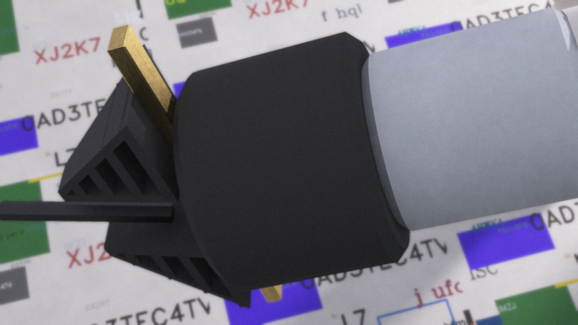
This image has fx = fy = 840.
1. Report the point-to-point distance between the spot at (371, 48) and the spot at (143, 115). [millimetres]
543 mm.
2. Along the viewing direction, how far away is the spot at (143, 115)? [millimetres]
256 mm.
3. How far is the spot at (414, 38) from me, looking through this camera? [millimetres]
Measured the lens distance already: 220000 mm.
I think there's been a mix-up: it looks like 783 mm, not 220000 mm.
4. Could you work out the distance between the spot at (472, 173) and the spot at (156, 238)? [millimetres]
119 mm.
